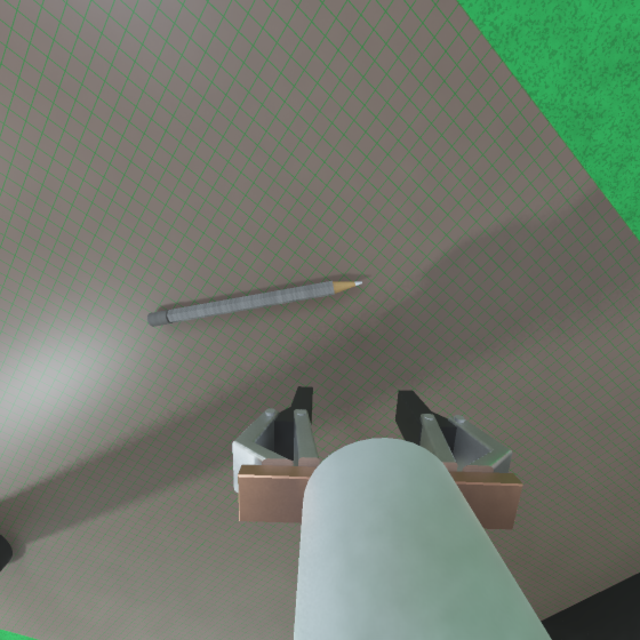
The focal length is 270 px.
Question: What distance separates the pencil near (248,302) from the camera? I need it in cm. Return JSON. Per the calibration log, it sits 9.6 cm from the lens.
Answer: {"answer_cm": 9.6}

